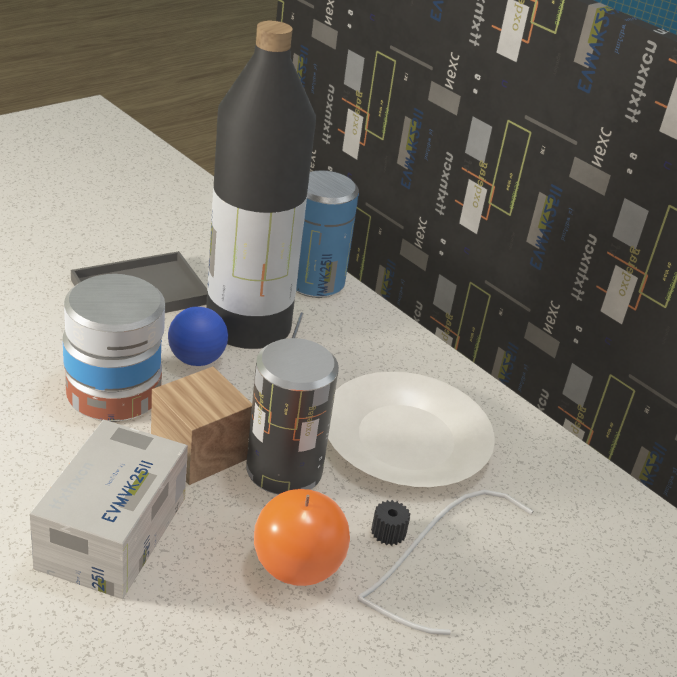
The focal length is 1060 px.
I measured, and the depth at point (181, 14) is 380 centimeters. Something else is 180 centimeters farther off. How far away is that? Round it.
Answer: It works out to 560 centimeters.
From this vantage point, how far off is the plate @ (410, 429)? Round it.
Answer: That's 96 centimeters.
